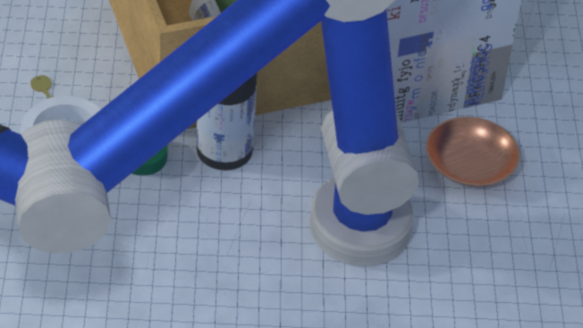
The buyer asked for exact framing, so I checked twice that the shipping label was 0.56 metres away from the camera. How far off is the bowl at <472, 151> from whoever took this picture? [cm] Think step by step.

Physical span ≈ 11.2 cm
Endpoints: (425, 147), (520, 155)
Span in pixels = √((520 - 425)² + (155 - 147)²) = 95 px
Focal length ≈ 1720 px
Distance from the camera = focal length × physical span / span in pixels = 1720 × 11.2 / 95 = 202.8 cm
